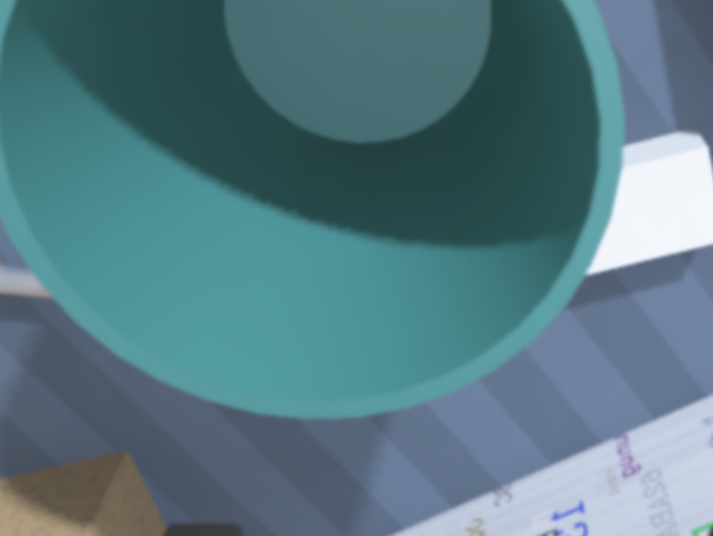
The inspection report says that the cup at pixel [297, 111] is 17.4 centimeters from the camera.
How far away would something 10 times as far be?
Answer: 174 centimeters
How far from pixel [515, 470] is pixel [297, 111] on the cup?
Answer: 8.9 centimeters
